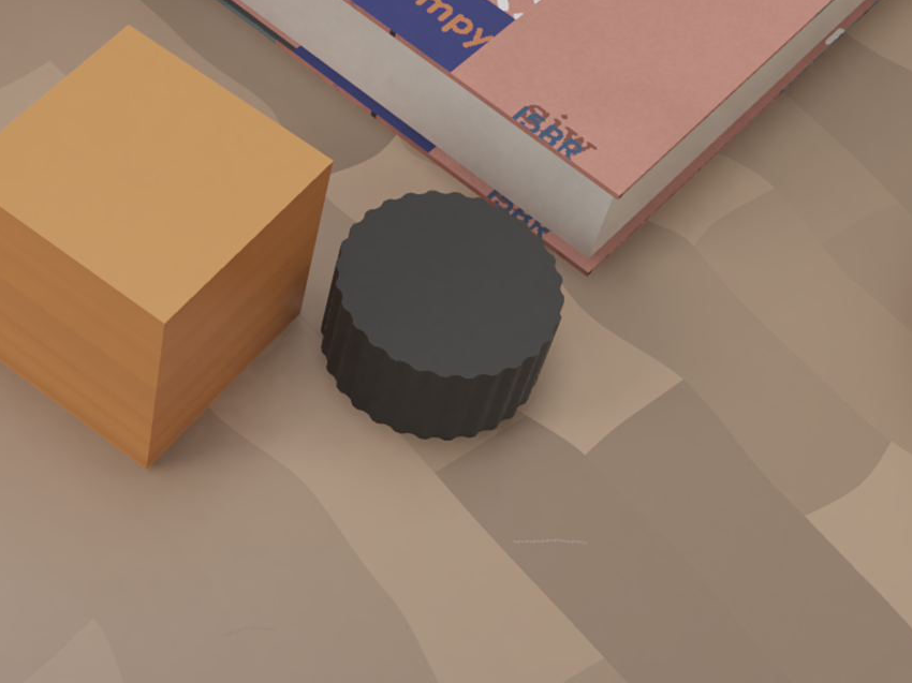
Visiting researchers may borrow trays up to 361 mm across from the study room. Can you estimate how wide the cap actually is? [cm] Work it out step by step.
Distance ≈ 27.0 cm
Opposite edges: (330, 288), (551, 343)
Span in pixels = √((551 − 330)² + (343 − 288)²) = 228 px
Focal length ≈ 2060 px
True span = distance × span in pixels / focal length = 27.0 × 228 / 2060 = 3.0 cm
